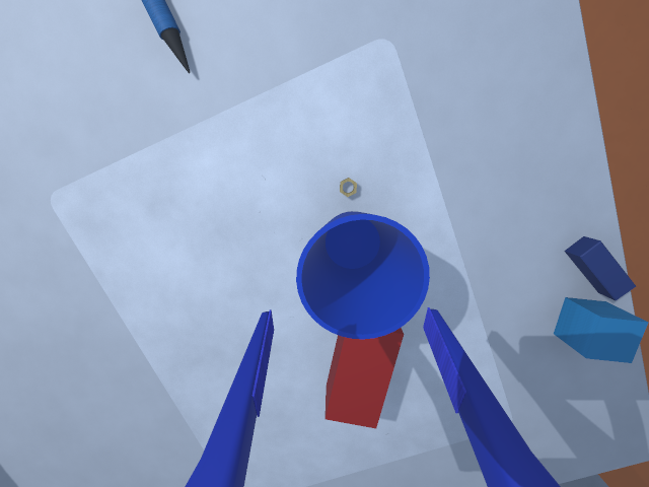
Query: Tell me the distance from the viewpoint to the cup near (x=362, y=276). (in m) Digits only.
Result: 0.232
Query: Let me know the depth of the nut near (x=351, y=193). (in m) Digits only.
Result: 0.23
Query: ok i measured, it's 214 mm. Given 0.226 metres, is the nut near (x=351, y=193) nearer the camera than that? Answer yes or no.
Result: Yes
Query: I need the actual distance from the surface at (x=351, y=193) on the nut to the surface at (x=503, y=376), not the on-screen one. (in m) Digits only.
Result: 0.206
